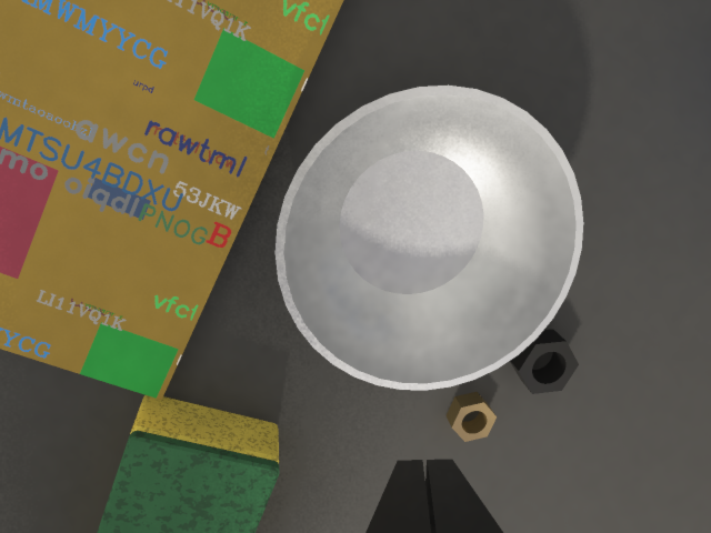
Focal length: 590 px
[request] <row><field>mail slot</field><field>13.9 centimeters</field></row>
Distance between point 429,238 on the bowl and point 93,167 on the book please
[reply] Taking depth into account, point 429,238 on the bowl and point 93,167 on the book are 13.1 centimeters apart.
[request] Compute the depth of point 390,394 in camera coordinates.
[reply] Point 390,394 is at a depth of 27.7 centimeters.
